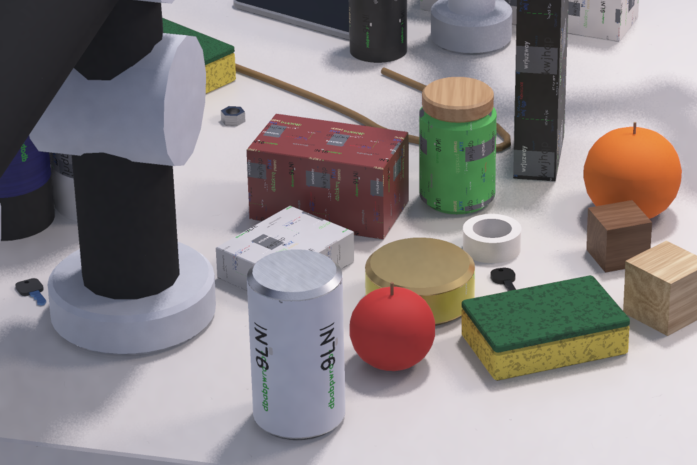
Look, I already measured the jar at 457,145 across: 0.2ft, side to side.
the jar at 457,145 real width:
0.2ft.
